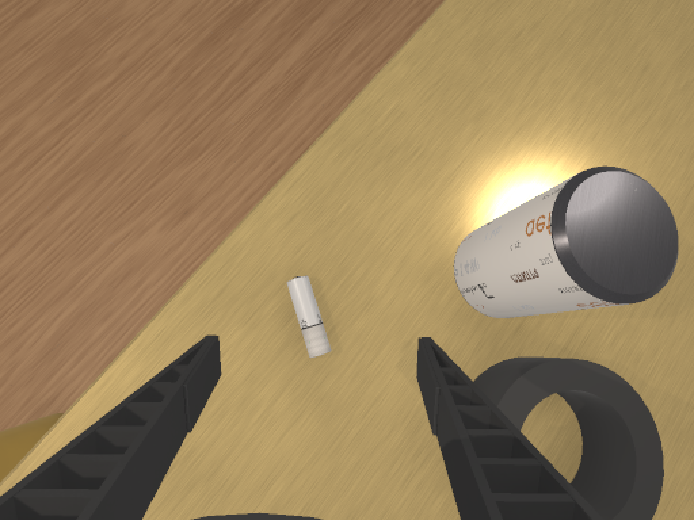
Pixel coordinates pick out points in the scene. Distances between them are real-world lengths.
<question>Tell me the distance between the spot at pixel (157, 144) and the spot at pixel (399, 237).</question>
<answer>~917 mm.</answer>
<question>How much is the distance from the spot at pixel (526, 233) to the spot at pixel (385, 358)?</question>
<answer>~125 mm.</answer>
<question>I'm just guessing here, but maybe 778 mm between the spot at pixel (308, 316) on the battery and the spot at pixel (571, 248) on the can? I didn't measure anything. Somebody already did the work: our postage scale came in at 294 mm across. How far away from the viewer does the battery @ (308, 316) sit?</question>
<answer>~291 mm.</answer>
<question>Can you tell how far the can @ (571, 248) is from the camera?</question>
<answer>~209 mm.</answer>
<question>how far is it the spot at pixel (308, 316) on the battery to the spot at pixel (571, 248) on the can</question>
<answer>~154 mm.</answer>
